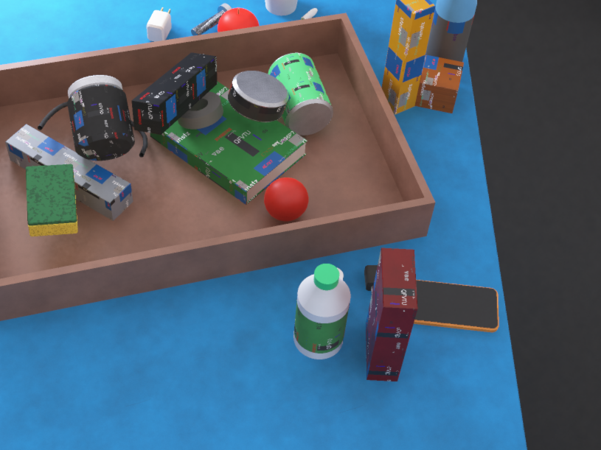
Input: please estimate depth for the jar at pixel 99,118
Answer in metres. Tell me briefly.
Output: Estimated at 1.32 m.
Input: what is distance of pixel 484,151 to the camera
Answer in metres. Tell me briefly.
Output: 2.31 m.
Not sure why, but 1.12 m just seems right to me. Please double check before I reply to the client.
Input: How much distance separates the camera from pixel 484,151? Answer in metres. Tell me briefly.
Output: It's roughly 2.31 m from the lens.
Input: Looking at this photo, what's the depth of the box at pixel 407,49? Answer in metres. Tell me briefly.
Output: That's 1.41 m.
